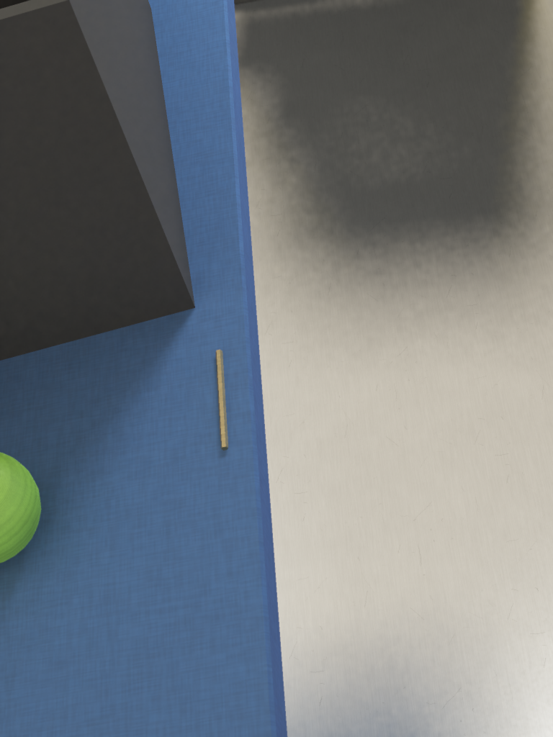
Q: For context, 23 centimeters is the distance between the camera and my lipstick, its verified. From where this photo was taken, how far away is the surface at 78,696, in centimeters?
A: Approximately 72.6 centimeters.
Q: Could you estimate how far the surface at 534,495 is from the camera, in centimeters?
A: Approximately 182.5 centimeters.
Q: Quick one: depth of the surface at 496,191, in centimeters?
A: Approximately 216.9 centimeters.
